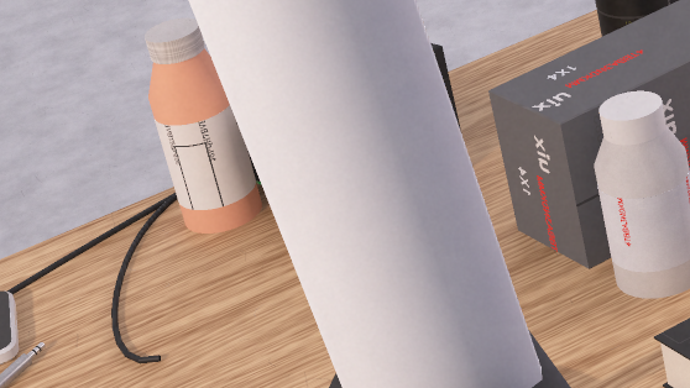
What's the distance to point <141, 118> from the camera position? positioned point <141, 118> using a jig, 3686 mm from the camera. 3686 mm.
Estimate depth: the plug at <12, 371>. 1232 mm.
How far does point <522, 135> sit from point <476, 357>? 455 mm.
